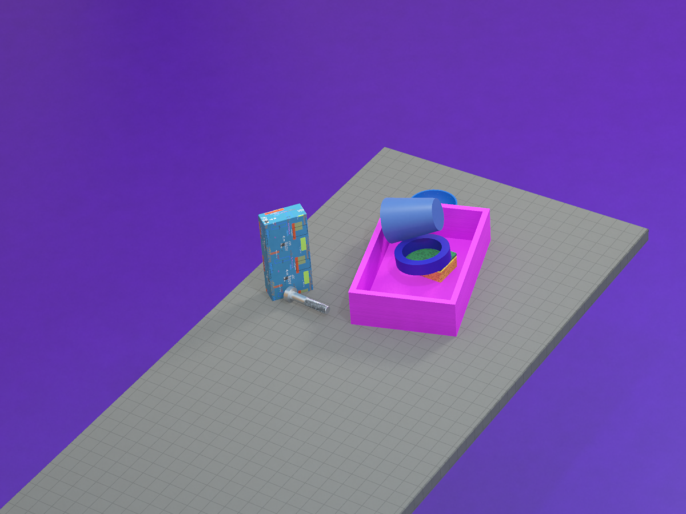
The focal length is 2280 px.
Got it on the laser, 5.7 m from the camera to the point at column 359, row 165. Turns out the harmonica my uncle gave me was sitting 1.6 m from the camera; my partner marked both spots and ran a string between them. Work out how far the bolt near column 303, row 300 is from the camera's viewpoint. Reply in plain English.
The distance from the camera to the bolt near column 303, row 300 is 4.23 m.

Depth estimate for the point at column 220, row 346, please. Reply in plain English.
Relative to the camera, the point at column 220, row 346 sits at a depth of 4.17 m.

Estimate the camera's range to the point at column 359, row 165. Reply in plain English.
Measured from the camera, the point at column 359, row 165 is 5.7 m away.

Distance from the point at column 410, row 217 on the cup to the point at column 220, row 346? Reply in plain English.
From the point at column 410, row 217 on the cup to the point at column 220, row 346 it is 0.43 m.

